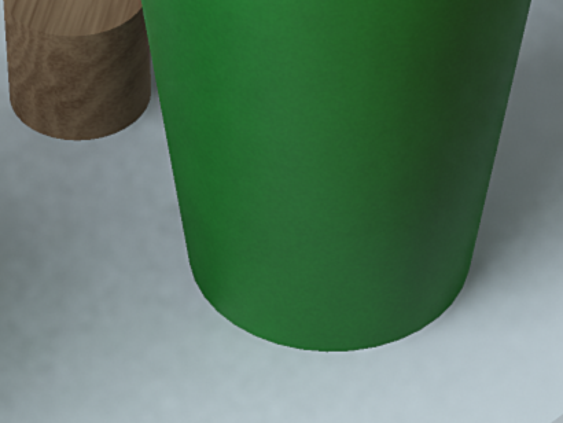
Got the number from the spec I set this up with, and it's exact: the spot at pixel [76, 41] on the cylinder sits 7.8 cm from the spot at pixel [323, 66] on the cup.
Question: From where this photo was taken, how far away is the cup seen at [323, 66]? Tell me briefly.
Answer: Depth: 44.2 cm.

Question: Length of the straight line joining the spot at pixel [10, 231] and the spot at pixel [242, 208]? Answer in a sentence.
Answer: It comes to 5.3 cm.

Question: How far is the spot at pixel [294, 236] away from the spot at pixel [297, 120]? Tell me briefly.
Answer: Straight line: 2.6 cm.

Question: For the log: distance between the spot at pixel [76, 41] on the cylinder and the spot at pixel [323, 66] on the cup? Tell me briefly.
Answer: According to the information above, 7.8 cm.

